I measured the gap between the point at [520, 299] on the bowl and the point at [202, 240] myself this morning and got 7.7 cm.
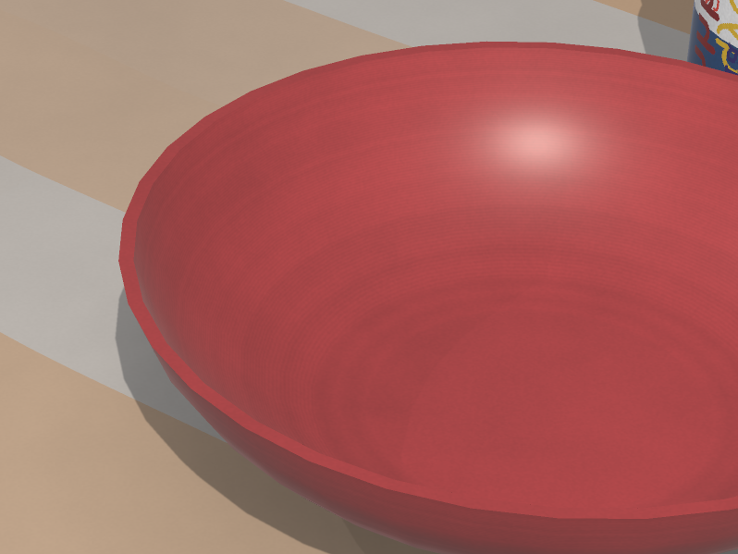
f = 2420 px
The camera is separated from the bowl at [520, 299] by 55.2 cm.
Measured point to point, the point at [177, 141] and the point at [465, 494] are 10.2 cm apart.
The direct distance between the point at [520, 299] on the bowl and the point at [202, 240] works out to 7.7 cm.
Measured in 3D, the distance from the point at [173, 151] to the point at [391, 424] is 7.6 cm.
